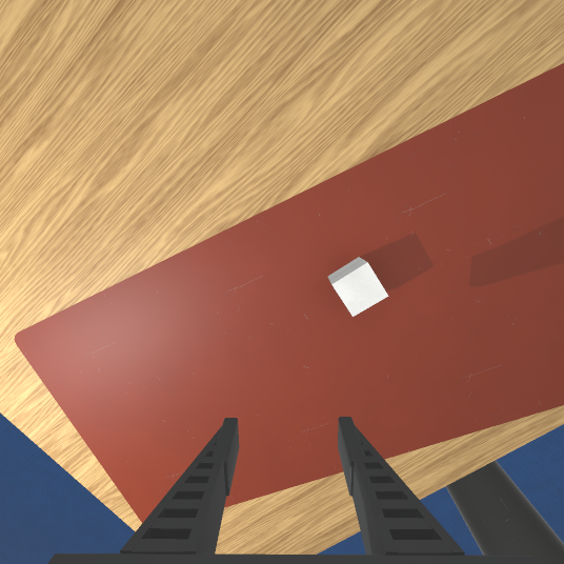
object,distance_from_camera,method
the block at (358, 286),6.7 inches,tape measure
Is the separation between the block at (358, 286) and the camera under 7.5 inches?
yes
